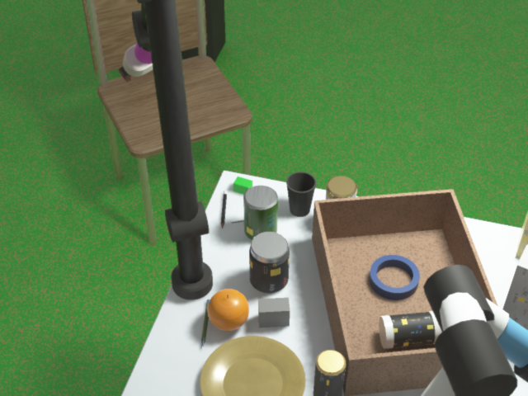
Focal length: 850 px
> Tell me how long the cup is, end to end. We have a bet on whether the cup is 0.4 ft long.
0.3 ft or so.
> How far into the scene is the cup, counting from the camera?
Around 6 ft.
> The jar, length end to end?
Estimated 0.4 ft.
